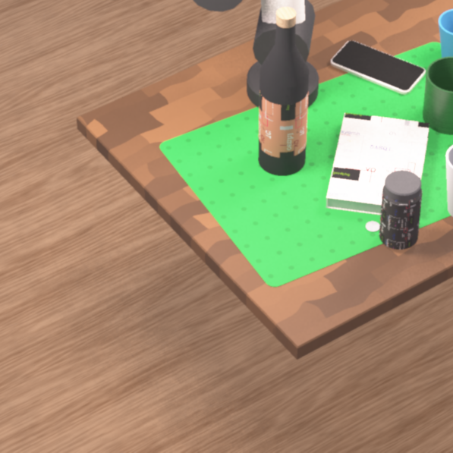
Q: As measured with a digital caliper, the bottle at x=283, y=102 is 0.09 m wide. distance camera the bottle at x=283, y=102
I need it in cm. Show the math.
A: Physical span ~ 9.0 cm, as given
Edge pixels: (260, 90), (307, 91)
Apparent span = sqrt((307 - 260)**2 + (91 - 90)**2) = 47 px
Focal length ~ 2030 px
Distance from the camera = focal length * physical span / apparent span = 2030 * 9.0 / 47 = 388.7 cm
